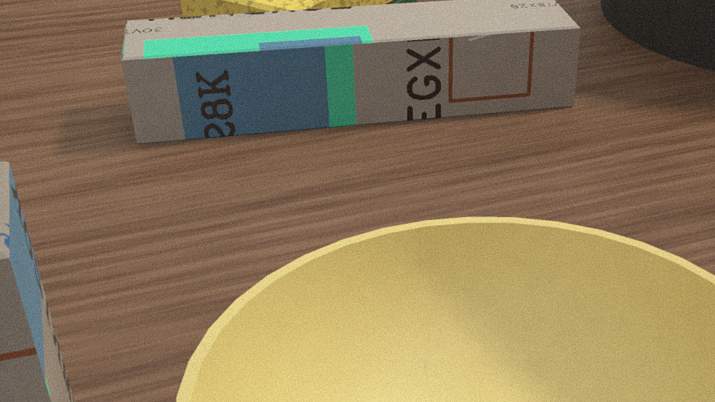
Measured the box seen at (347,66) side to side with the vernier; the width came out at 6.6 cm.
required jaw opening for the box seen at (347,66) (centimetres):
6.6
